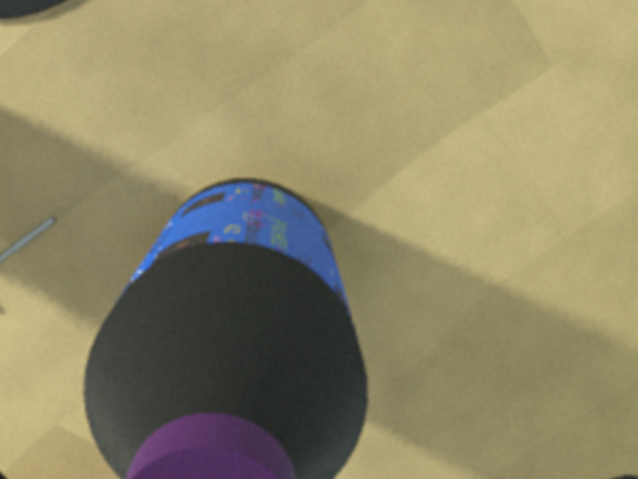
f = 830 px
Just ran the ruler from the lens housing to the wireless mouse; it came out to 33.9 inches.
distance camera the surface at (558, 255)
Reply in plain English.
I'd say 12.2 inches.

